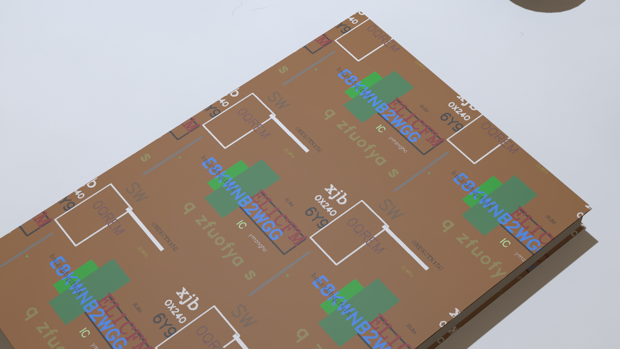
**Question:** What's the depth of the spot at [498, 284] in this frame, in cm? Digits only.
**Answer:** 38.1

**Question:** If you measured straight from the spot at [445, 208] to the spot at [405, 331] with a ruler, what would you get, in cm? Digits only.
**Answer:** 5.5

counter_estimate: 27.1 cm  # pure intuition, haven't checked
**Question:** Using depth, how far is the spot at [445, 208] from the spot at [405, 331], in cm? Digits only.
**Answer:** 5.5

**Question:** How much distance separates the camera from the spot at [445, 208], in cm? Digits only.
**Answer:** 39.3

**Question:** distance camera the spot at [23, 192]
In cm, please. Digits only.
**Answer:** 42.5

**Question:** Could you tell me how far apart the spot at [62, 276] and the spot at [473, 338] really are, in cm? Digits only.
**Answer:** 15.6

